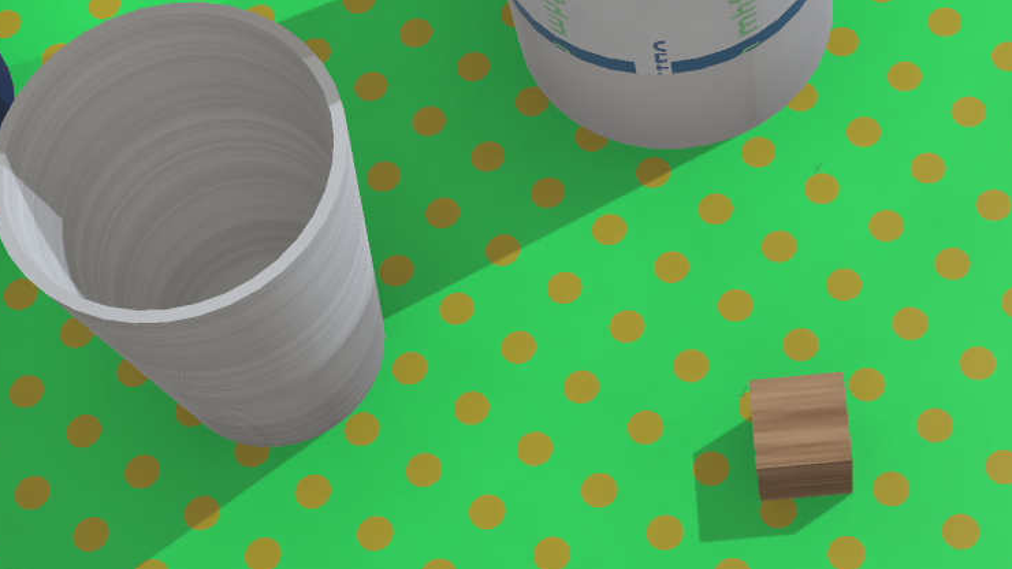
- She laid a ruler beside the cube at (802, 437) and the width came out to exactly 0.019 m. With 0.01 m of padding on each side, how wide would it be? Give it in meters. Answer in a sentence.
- That would be 0.039 m.
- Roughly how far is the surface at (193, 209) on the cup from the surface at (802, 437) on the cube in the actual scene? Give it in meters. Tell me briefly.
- 0.136 m
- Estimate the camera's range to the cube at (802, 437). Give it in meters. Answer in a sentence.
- It's 0.452 m away.
